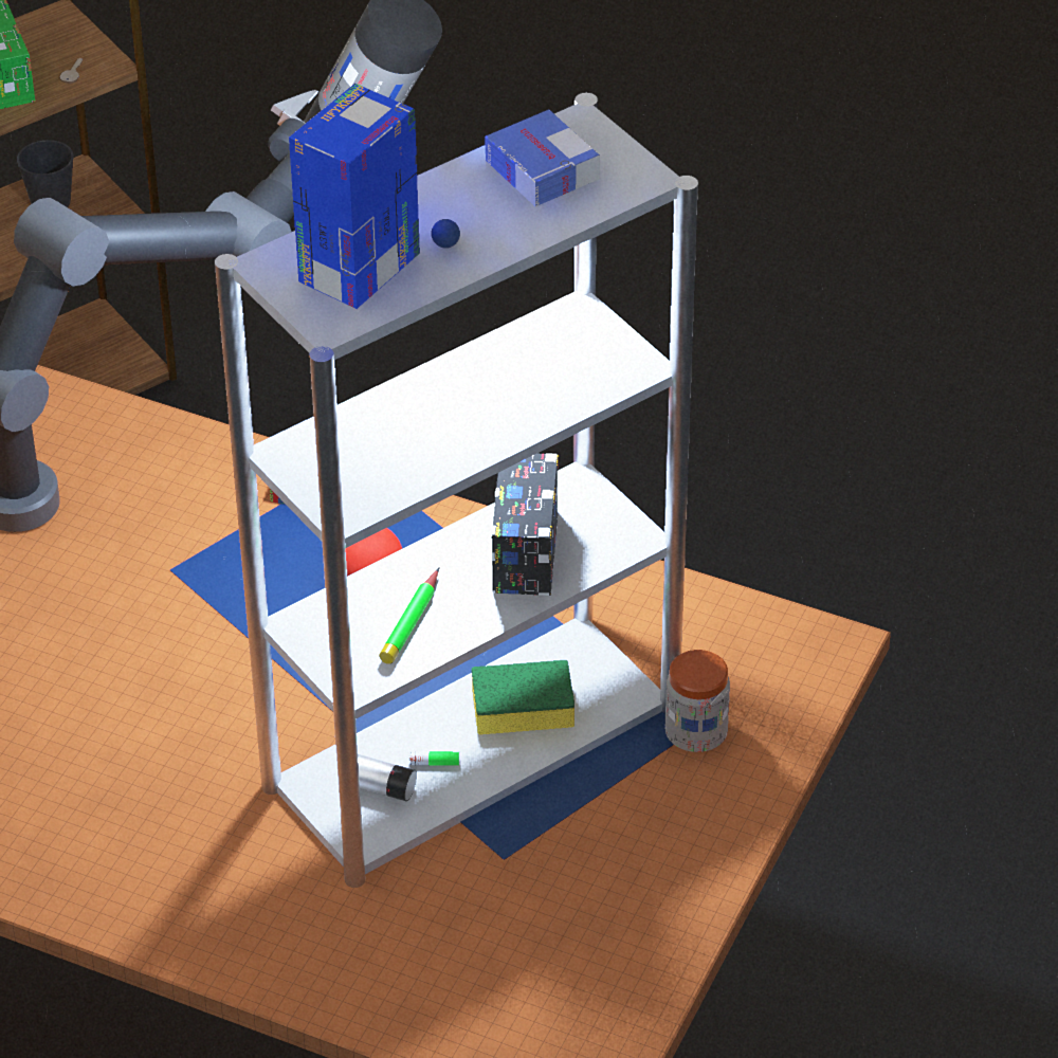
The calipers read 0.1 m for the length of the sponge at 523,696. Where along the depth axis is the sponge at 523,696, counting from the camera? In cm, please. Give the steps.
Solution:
True span = 10.0 cm (as stated)
Opposite edges: (473, 701), (573, 693)
Span in pixels = sqrt((573 - 473)^2 + (701 - 693)^2) = 100 px
Focal length ≈ 3510 px
Depth = focal length * true span / span in pixels = 3510 * 10.0 / 100 = 351.0 cm
